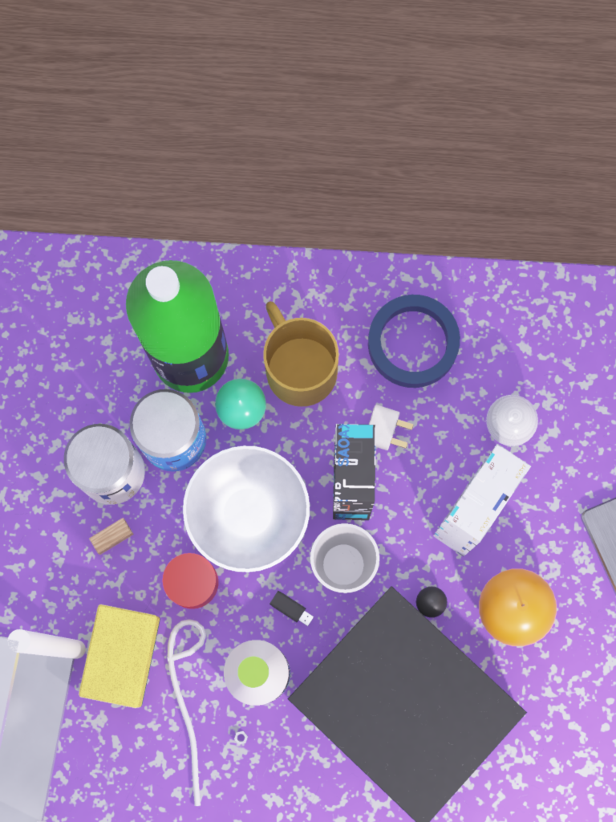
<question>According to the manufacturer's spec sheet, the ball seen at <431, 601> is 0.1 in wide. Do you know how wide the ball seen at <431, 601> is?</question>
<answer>It looks closer to 0.1 ft, so I'd double-check that 0.1 in.</answer>
